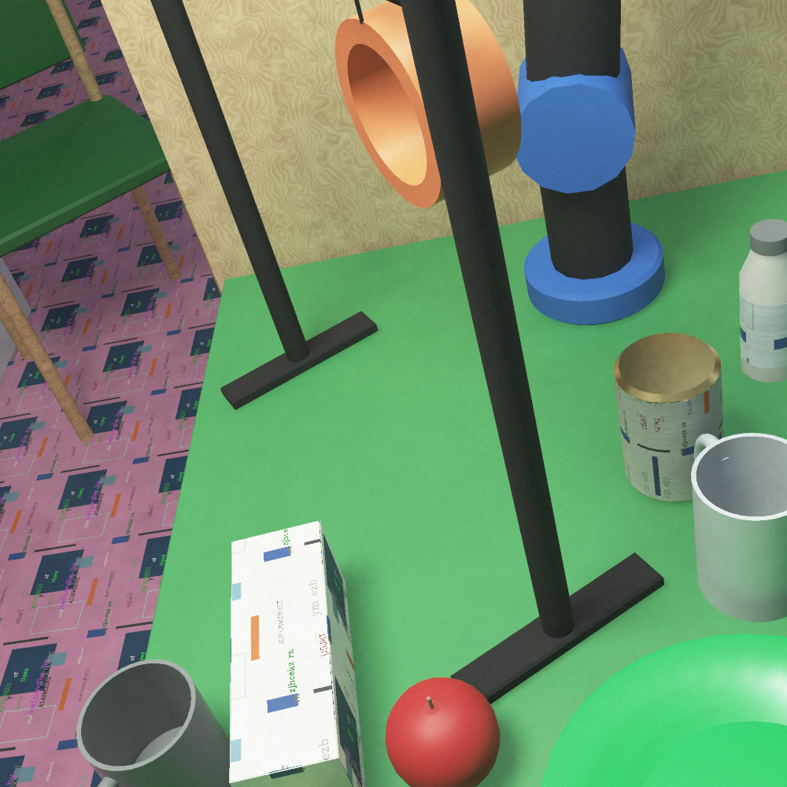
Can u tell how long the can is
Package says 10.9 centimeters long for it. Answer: 10.9 centimeters end to end.
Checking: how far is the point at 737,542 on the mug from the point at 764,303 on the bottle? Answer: I get 20.6 centimeters.
